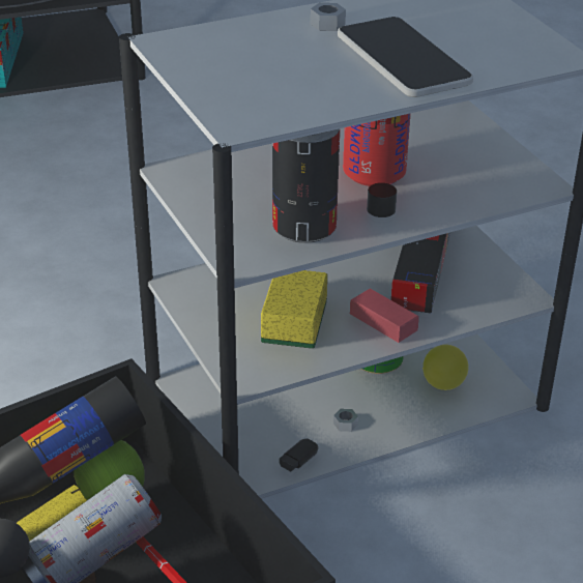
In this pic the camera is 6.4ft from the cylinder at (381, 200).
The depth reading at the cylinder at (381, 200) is 6.4ft.
